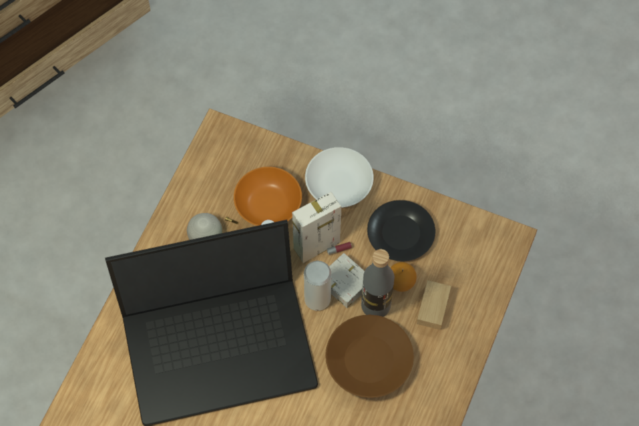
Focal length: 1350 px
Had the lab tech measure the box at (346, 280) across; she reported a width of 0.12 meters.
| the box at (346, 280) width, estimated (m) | 0.12 |
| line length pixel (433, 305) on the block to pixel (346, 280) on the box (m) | 0.25 |
